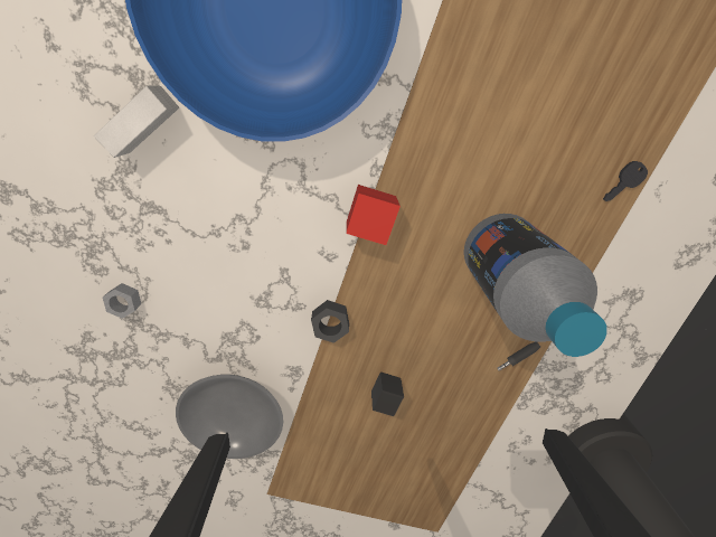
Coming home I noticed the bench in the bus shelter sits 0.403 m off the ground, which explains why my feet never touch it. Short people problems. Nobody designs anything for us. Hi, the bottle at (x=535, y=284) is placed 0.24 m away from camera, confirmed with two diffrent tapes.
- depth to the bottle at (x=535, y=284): 0.24 m.
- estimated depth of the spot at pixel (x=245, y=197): 0.321 m.
